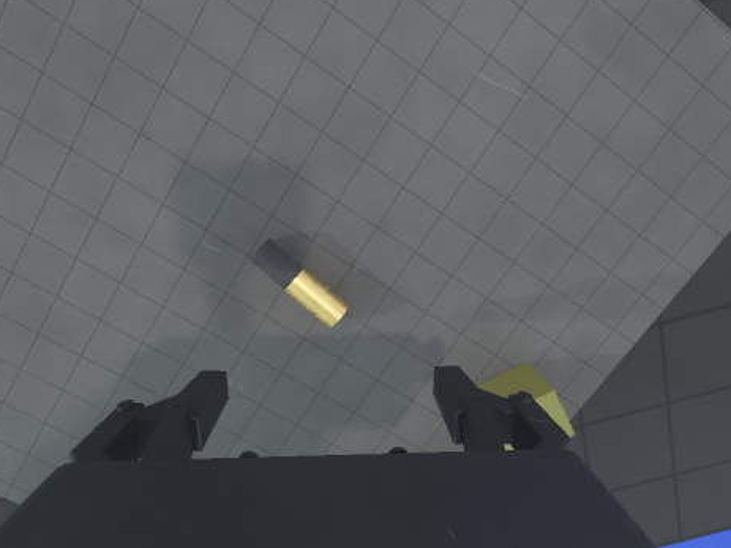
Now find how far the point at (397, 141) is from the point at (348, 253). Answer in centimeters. roughly 5.7 centimetres
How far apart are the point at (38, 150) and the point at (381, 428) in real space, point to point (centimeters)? roughly 21.5 centimetres
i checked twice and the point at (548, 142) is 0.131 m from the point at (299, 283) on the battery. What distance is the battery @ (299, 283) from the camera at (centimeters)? roughly 17.1 centimetres
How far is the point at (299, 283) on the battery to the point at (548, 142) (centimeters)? 13.1 centimetres
